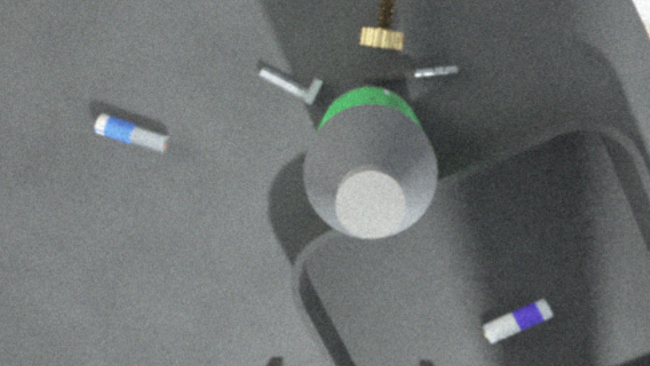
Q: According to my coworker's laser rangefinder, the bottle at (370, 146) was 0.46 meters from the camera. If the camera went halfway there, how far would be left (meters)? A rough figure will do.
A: 0.23 meters
